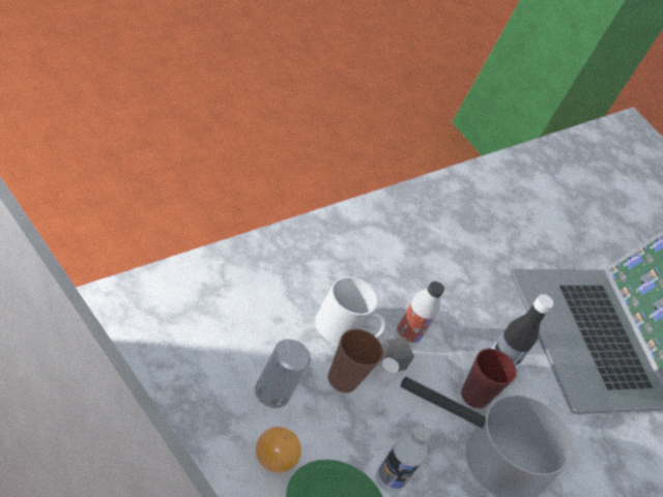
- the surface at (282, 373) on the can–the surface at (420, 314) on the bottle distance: 1 ft
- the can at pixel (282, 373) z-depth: 8 ft
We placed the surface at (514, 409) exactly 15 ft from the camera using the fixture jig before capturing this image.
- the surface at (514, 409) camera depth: 15 ft
